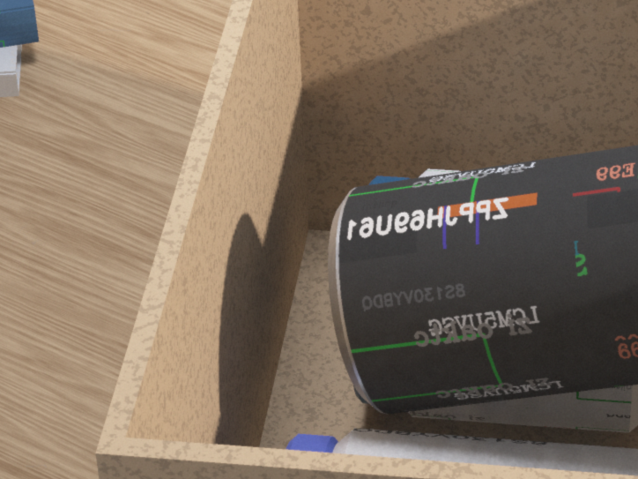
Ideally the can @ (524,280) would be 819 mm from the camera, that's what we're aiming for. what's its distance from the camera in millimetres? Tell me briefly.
Around 703 mm.
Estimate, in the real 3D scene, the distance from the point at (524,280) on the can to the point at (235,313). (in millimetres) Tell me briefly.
Roughly 113 mm.
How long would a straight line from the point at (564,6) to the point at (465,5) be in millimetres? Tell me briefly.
I'd say 36 mm.
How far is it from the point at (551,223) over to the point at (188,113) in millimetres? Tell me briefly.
They're about 327 mm apart.
